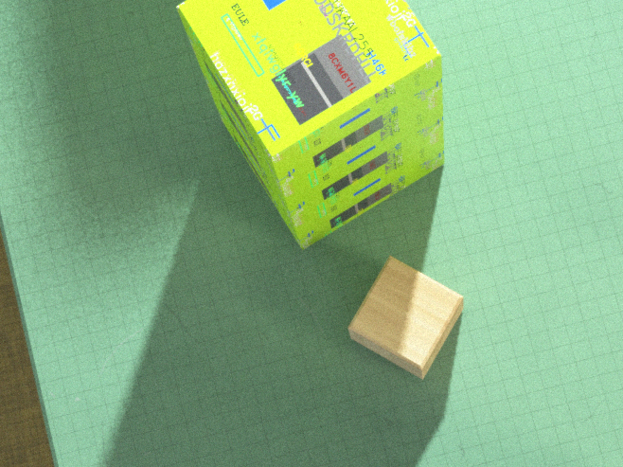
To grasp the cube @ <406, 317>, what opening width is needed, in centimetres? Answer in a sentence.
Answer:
The span of the cube @ <406, 317> from edge to edge is 3.8 centimeters.
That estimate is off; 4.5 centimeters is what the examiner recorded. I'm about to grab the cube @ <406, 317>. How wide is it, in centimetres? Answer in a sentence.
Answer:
The span of the cube @ <406, 317> from edge to edge is 4.5 centimeters.
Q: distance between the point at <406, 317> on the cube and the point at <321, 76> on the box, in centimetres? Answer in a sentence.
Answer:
The vector from the point at <406, 317> on the cube to the point at <321, 76> on the box has a length of 20.8 centimeters.
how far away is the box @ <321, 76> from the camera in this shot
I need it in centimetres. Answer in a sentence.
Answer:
The distance between the lens and the box @ <321, 76> is 112.8 centimeters.
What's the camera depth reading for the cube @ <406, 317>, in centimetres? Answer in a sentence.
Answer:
The range from the camera to the cube @ <406, 317> is 128.9 centimeters.
